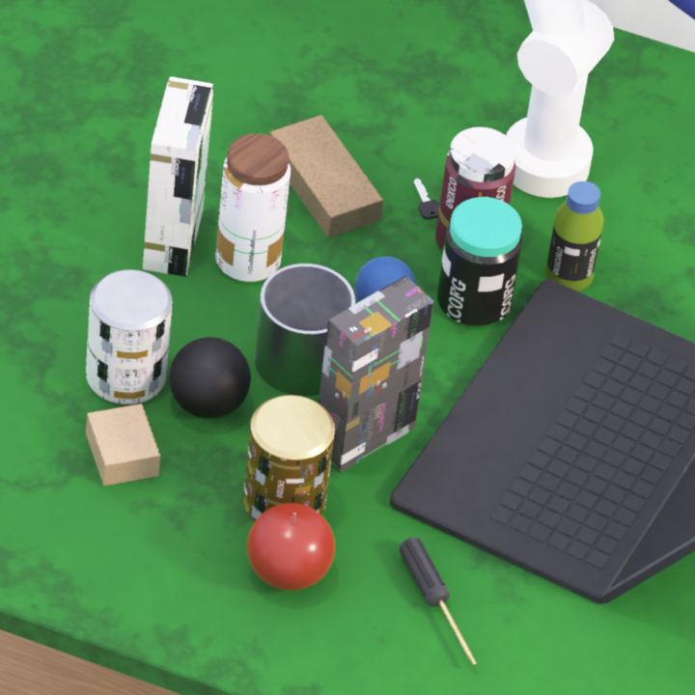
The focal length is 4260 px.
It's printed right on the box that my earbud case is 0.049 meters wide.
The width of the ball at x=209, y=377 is 0.07 meters.
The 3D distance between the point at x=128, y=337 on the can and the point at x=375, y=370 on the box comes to 0.23 meters.
